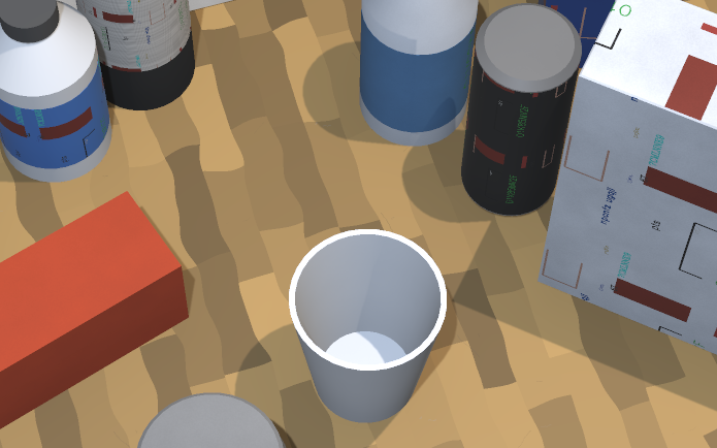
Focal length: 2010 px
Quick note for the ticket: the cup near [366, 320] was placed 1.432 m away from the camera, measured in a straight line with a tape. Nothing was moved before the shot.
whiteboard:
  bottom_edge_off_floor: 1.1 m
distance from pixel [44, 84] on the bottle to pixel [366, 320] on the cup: 0.281 m.
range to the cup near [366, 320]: 1.432 m.
